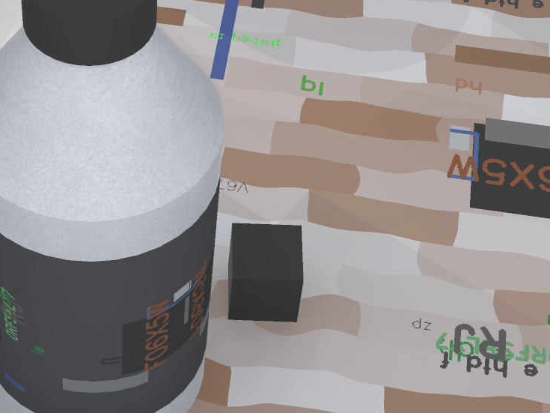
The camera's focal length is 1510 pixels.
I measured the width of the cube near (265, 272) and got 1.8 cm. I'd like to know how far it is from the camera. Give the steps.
Actual span = 1.8 cm (given)
Opposite edges: (228, 271), (302, 273)
Span in pixels = sqrt((302 - 228)^2 + (273 - 271)^2) = 74 px
Distance = focal length * actual span / span in pixels = 1510 * 1.8 / 74 = 36.7 cm
